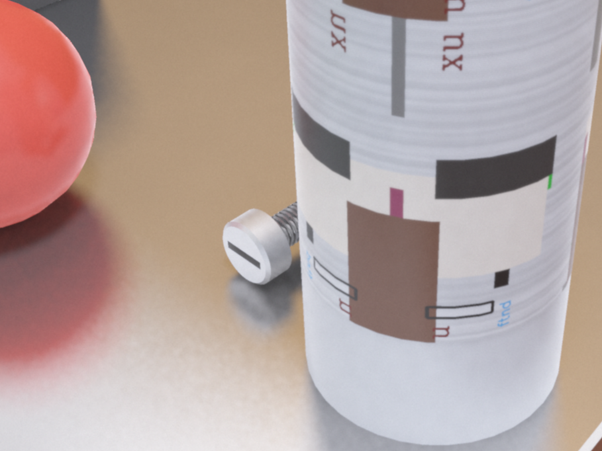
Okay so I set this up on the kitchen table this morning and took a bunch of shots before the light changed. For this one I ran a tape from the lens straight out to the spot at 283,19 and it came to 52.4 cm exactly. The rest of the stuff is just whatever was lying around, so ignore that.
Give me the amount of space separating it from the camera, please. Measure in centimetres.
52.4 centimetres
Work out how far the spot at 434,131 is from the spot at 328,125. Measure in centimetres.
about 2.8 centimetres
